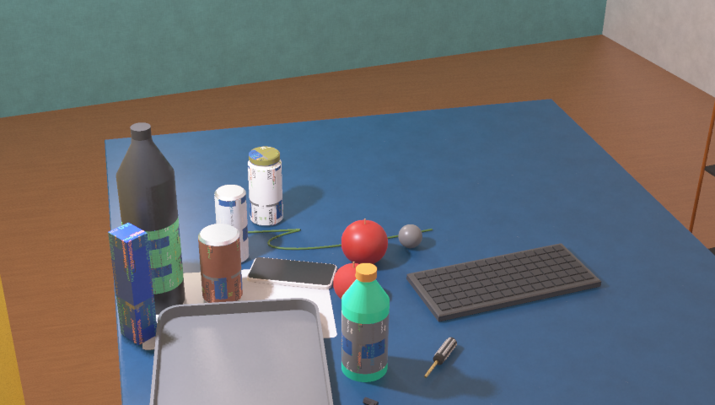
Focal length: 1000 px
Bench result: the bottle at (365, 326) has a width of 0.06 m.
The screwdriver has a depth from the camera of 1.36 m.
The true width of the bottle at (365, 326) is 0.06 m.
